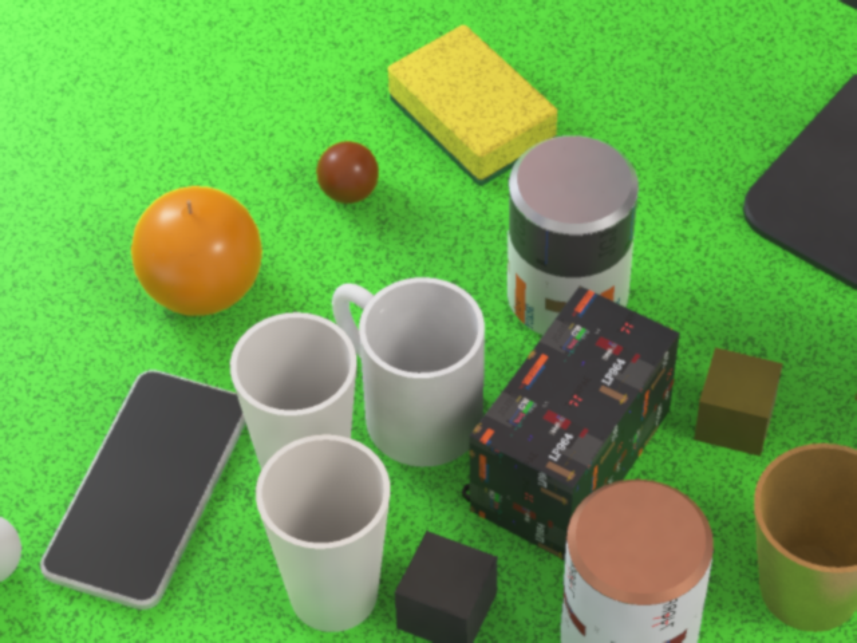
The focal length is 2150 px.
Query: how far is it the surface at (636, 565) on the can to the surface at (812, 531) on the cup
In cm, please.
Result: approximately 16.2 centimetres
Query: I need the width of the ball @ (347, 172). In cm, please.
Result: approximately 3.9 centimetres
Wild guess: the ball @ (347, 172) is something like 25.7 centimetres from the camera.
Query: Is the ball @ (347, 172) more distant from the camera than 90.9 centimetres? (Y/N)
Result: Y
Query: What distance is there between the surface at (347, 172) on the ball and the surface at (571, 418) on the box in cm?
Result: approximately 25.6 centimetres
